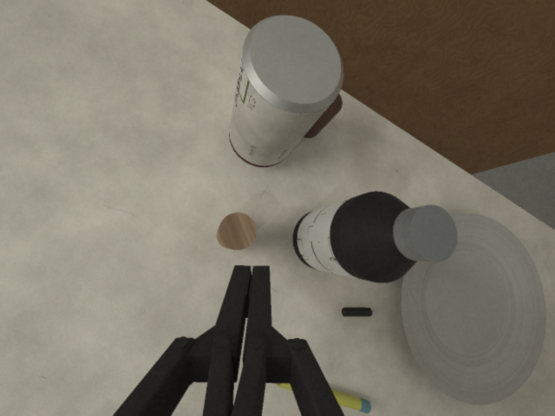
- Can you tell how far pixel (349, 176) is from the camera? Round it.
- about 29 cm
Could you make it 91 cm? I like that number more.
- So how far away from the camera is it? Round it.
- about 29 cm
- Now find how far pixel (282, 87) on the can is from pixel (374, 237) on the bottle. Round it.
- about 10 cm
